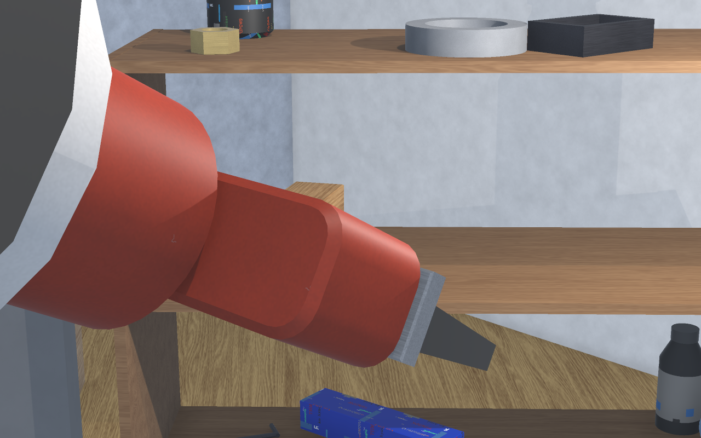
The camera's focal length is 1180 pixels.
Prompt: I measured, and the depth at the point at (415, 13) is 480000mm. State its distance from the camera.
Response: I think there's been a mix-up: it looks like 3559mm, not 480000mm.

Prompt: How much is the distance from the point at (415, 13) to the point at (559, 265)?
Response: 2474mm.

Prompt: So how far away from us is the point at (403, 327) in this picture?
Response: 244mm.

